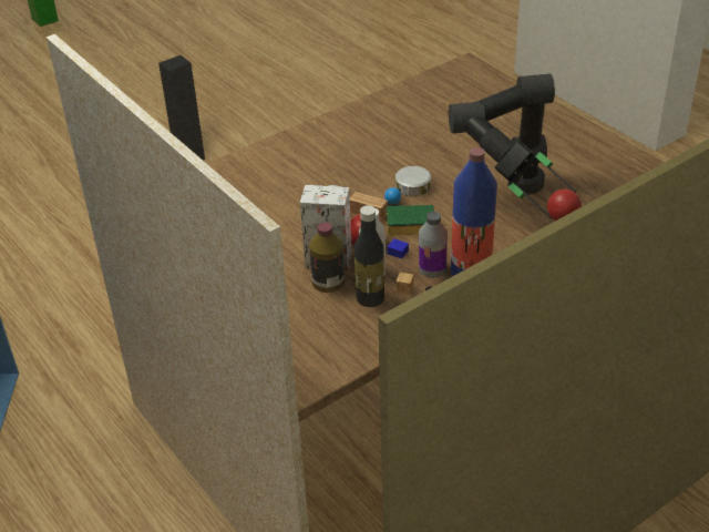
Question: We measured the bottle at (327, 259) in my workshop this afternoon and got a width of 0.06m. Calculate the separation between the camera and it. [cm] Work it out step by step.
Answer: True span ≈ 6.0 cm (from the question)
Endpoints: (311, 258), (343, 256)
Span in the image = √((343 - 311)² + (258 - 256)²) = 32 px
Focal length ≈ 1070 px
Distance = focal length × true span / span in the image = 1070 × 6.0 / 32 = 200.6 cm
